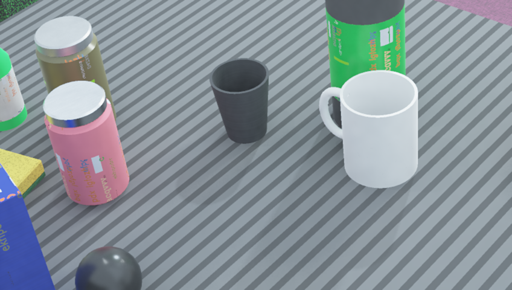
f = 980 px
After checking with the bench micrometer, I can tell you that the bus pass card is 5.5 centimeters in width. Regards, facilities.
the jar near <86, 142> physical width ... 7 centimeters
